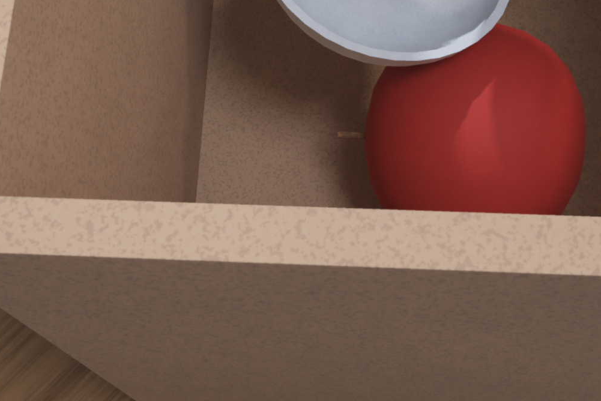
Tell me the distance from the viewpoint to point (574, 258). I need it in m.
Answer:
0.16 m.
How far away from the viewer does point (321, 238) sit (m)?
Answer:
0.163 m.
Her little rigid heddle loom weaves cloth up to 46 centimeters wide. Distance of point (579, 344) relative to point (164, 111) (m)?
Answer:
0.165 m.
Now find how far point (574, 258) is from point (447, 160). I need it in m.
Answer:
0.16 m.
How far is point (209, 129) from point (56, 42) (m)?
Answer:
0.201 m.
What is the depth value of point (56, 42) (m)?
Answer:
0.206 m.
